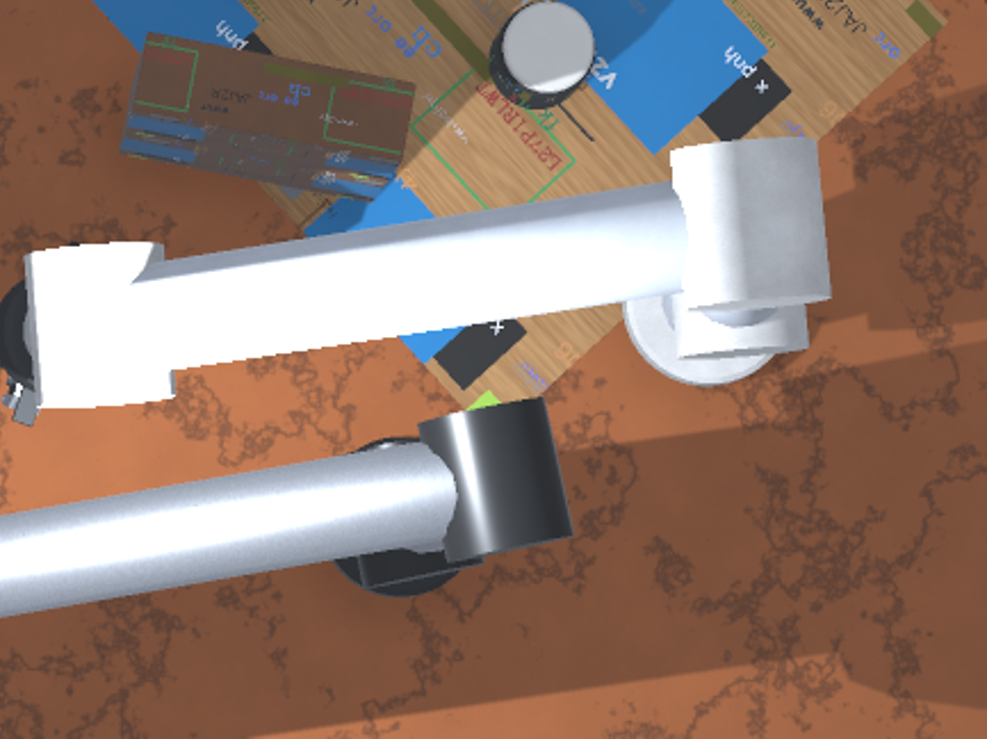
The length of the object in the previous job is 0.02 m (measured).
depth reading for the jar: 4.8 m
